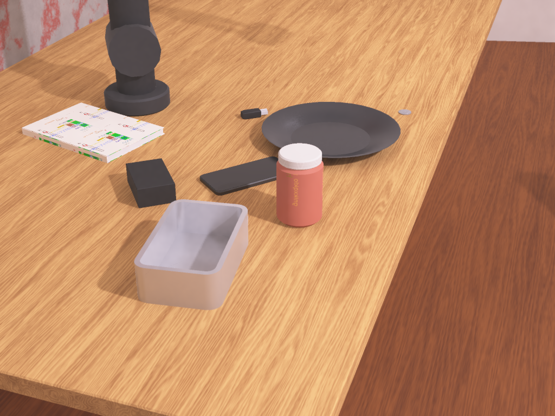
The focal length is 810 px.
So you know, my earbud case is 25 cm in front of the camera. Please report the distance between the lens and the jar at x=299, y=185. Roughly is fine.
119 cm
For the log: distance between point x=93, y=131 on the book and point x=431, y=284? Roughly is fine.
123 cm
